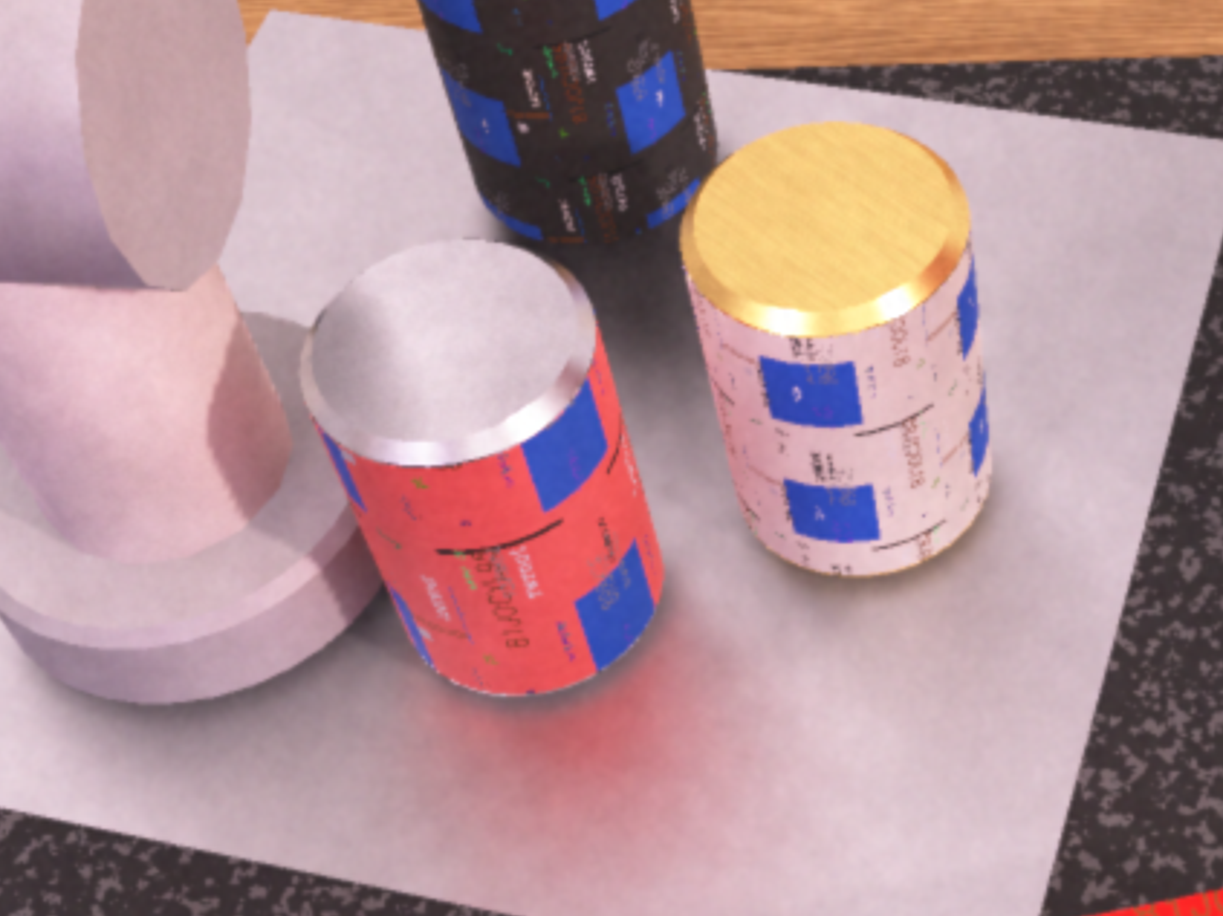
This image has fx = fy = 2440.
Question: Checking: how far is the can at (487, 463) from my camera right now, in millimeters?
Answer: The camera is 588mm from the can at (487, 463).

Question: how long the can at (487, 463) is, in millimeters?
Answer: It's about 124mm long.

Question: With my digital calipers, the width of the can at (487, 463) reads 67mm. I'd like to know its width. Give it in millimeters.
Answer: Based on your figure, 67mm.

